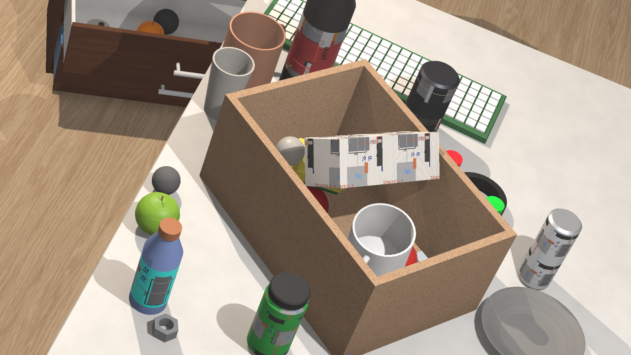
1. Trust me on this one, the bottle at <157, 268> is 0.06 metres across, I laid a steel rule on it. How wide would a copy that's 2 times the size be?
0.12 metres
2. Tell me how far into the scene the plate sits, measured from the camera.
2.62 metres
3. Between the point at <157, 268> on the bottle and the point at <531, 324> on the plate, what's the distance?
0.69 metres
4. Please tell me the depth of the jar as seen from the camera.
2.33 metres
